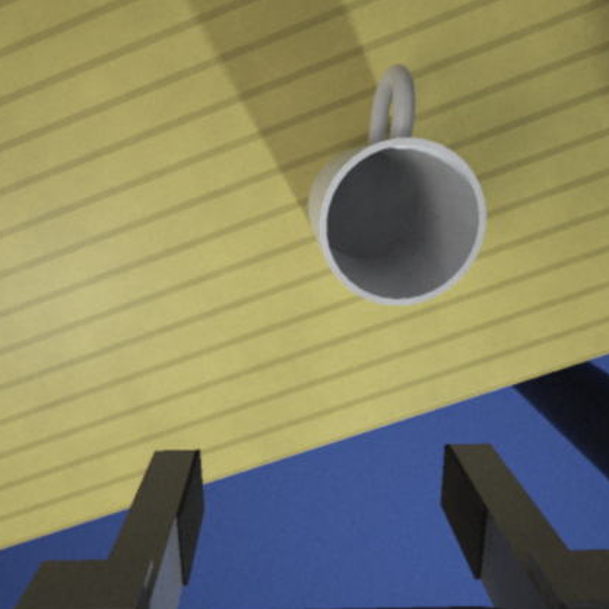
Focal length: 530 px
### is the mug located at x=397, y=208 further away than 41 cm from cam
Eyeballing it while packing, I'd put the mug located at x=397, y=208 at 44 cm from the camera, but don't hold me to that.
No.

